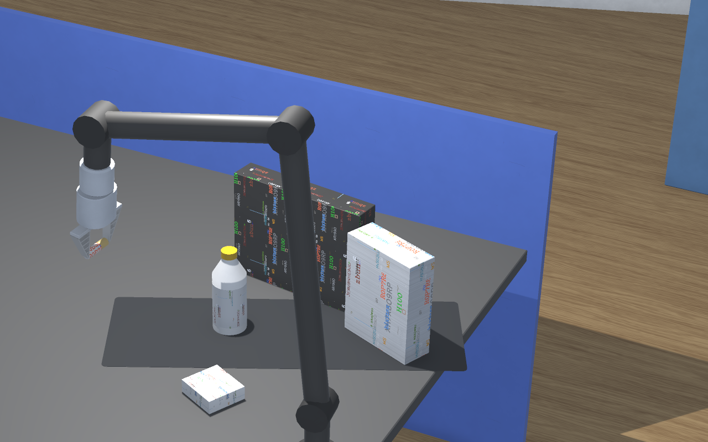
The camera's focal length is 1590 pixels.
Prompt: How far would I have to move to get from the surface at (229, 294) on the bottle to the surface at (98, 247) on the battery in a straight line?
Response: approx. 0.41 m

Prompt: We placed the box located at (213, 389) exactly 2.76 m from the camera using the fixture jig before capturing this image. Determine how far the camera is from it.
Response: 2.76 m

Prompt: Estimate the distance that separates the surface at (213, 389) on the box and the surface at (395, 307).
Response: approx. 0.36 m

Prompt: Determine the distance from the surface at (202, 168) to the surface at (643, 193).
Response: approx. 1.73 m

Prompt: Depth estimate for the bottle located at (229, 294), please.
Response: approx. 2.91 m

